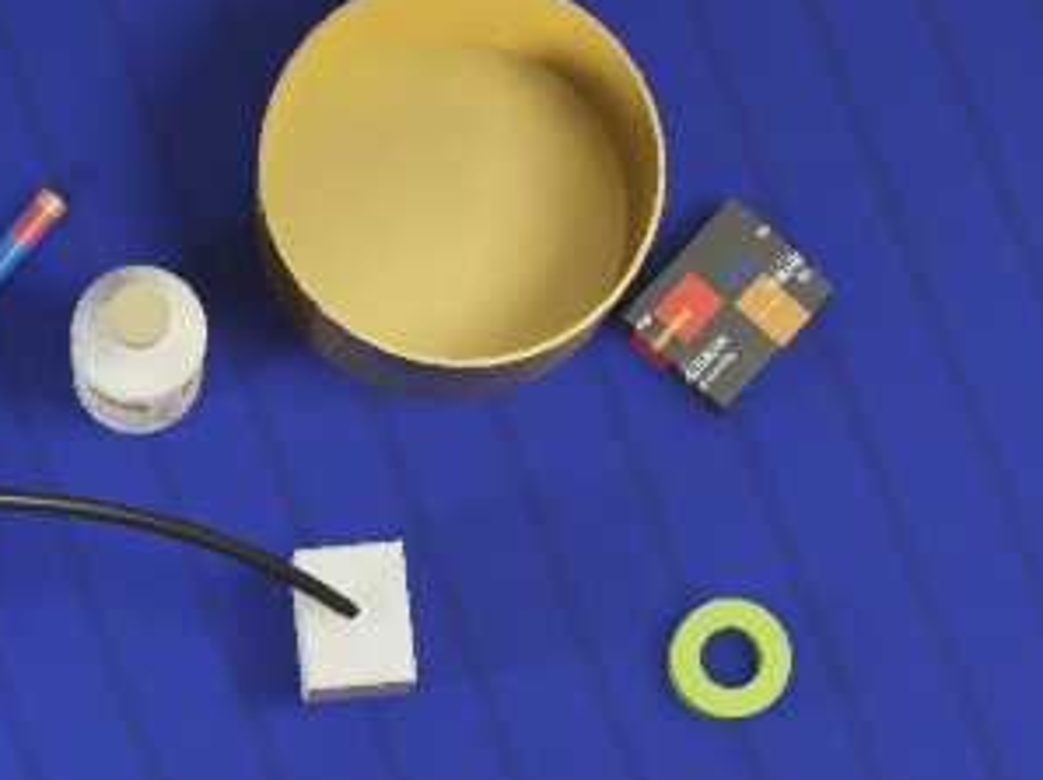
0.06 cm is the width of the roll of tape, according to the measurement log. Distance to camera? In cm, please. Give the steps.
0.06 cm can't be right, so I'll go by the picture.
Actual size ≈ 6.0 cm
Edge pixels: (670, 659), (789, 659)
Size in pixels = 789 - 670 = 119 px
Focal length ≈ 4740 px
Distance from the camera = focal length × actual size / size in pixels = 4740 × 6.0 / 119 = 239.0 cm
